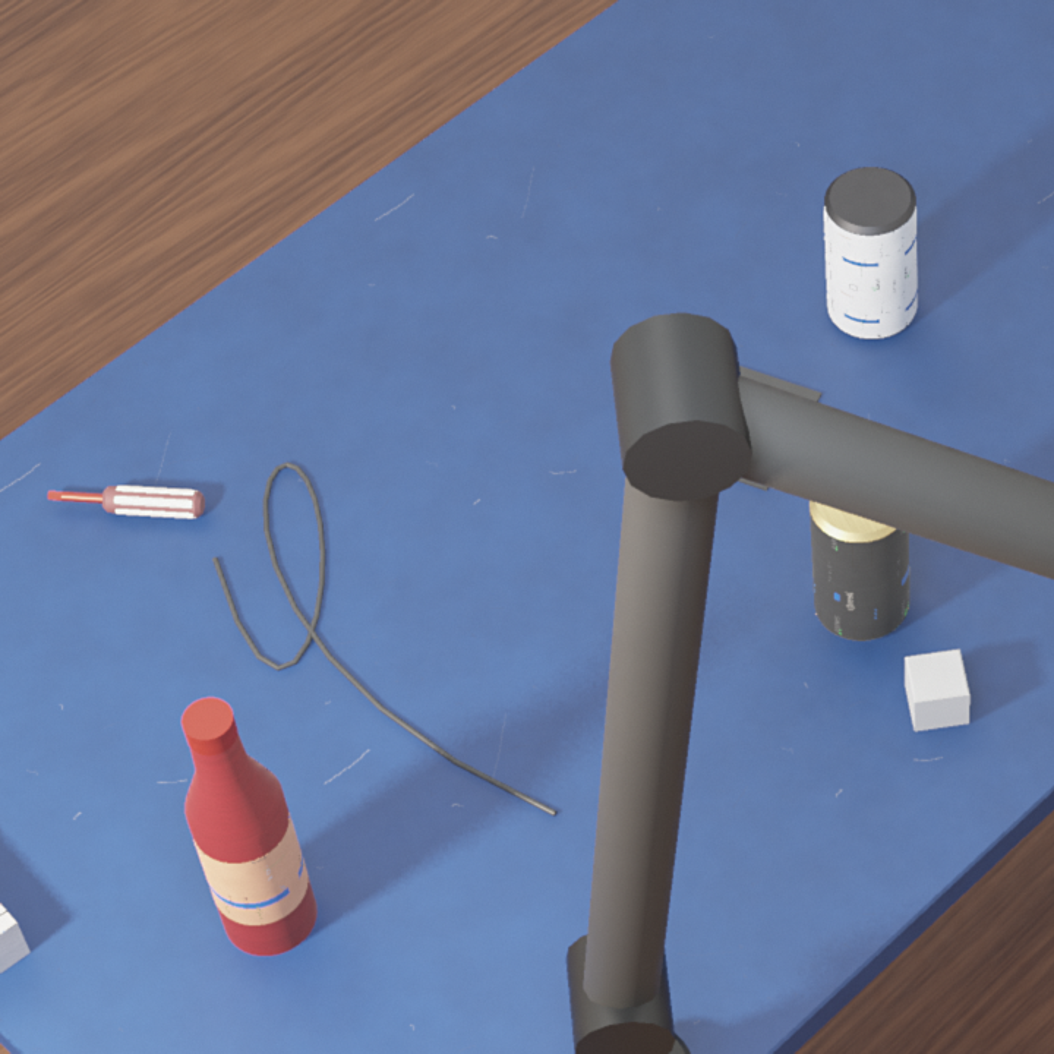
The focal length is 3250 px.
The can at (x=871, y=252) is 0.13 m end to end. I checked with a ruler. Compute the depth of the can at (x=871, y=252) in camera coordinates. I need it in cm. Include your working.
Real span = 13.0 cm (your figure)
Edge pixels: (870, 167), (870, 338)
Span in pixels = 338 - 167 = 171 px
Distance = focal length * real span / span in pixels = 3250 * 13.0 / 171 = 247.1 cm
